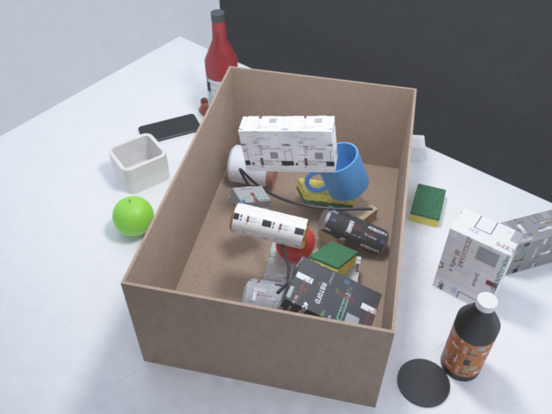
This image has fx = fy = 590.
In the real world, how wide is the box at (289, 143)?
Around 4.2 inches across.
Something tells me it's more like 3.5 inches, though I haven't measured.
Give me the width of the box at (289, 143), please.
That'd be about 4.2 inches.
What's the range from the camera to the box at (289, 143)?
About 43.3 inches from the camera.
